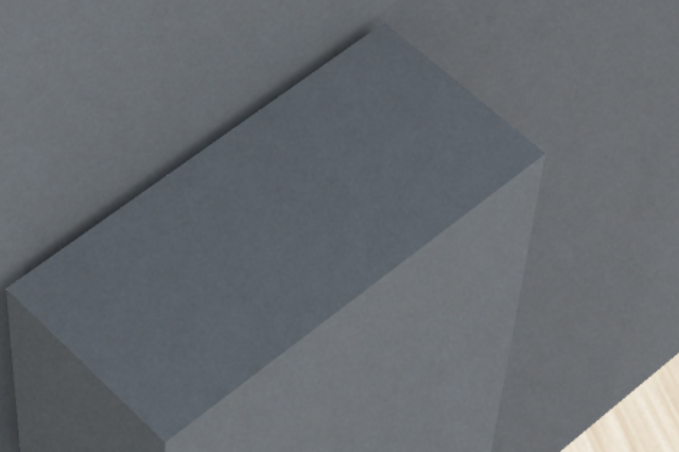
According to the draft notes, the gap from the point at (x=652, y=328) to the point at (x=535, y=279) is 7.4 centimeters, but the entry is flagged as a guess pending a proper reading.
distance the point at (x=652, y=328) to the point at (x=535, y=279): 6 centimeters
